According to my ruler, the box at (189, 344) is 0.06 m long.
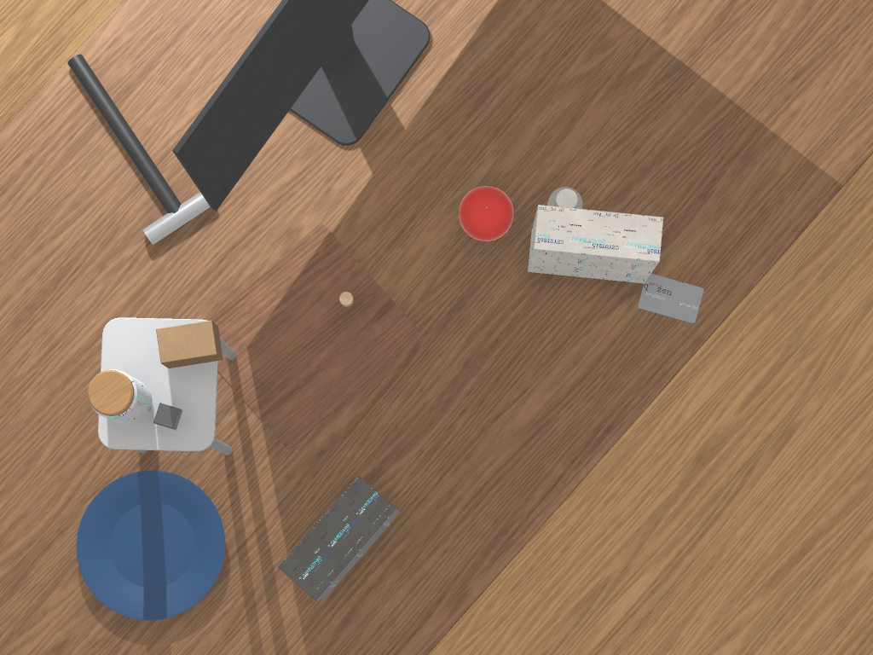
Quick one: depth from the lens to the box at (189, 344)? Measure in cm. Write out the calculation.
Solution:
Real size ≈ 6.0 cm (from the question)
Edge pixels: (158, 349), (219, 339)
Apparent size = √((219 - 158)² + (349 - 339)²) = 62 px
Focal length ≈ 1920 px
Depth = focal length · real size / apparent size = 1920 · 6.0 / 62 = 185.8 cm
